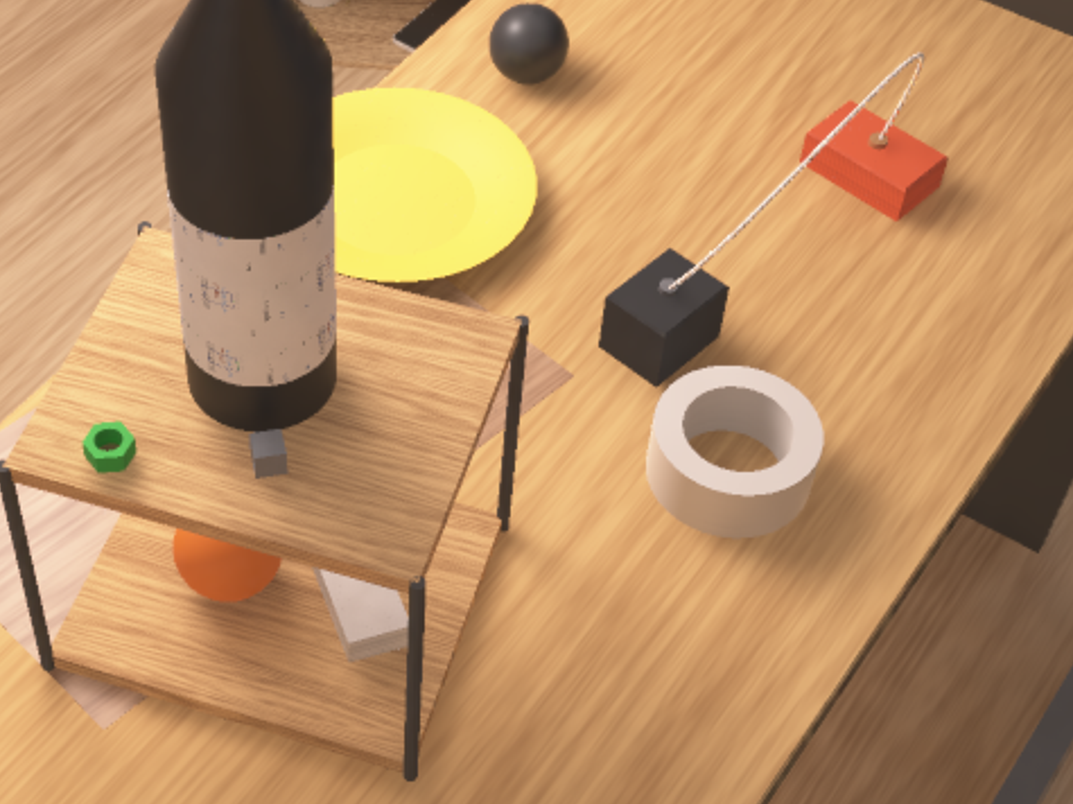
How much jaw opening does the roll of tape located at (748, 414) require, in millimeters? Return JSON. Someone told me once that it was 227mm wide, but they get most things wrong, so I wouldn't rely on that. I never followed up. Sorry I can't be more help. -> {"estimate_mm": 111}
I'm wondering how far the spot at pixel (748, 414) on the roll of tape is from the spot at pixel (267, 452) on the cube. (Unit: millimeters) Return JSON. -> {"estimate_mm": 433}
